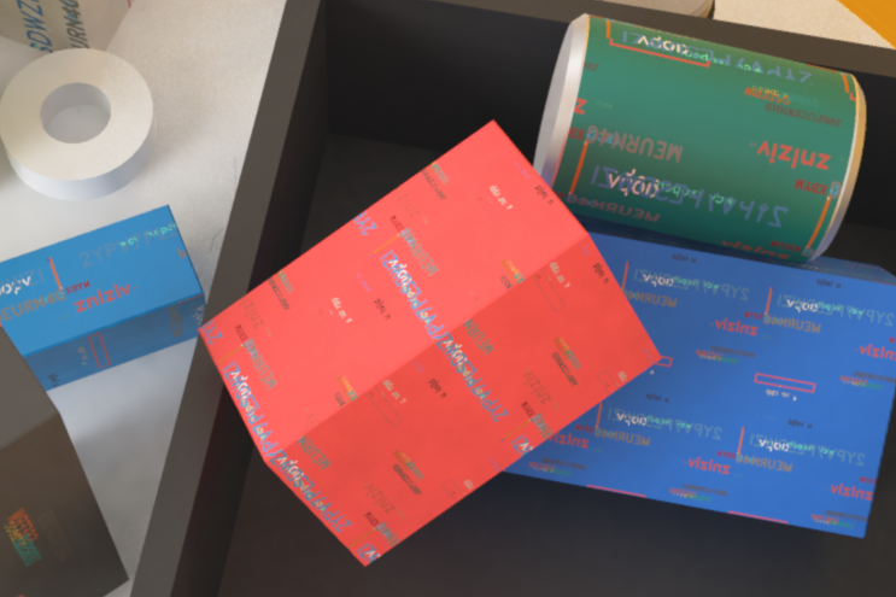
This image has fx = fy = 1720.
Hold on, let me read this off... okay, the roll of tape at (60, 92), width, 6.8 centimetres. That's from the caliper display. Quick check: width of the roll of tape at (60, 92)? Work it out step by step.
True size ~ 6.8 cm (as stated)
There's nothing to calculate: the width is 6.8 cm.
